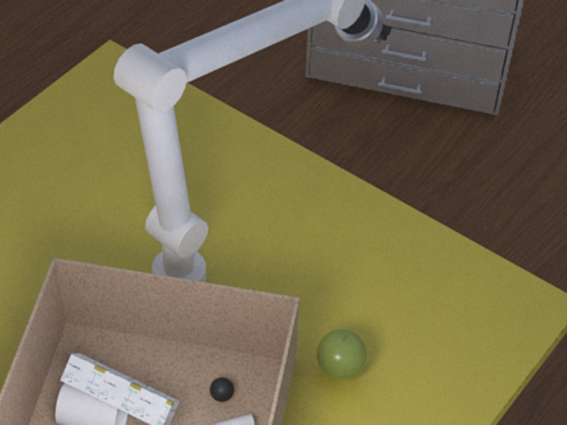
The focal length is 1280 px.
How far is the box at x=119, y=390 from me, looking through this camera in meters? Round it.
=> 1.9 m.
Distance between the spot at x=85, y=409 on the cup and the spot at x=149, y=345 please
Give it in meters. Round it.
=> 0.2 m.
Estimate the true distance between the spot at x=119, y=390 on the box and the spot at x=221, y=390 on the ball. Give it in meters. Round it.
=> 0.2 m.
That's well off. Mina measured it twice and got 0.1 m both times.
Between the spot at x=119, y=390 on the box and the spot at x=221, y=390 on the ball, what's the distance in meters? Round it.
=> 0.1 m.
